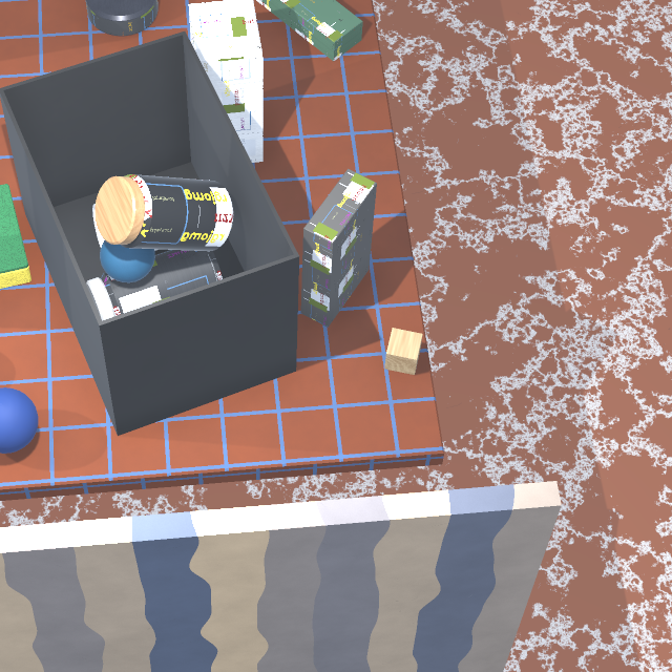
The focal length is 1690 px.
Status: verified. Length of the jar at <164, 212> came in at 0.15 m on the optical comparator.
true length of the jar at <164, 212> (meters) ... 0.15
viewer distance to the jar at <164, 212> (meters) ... 1.78
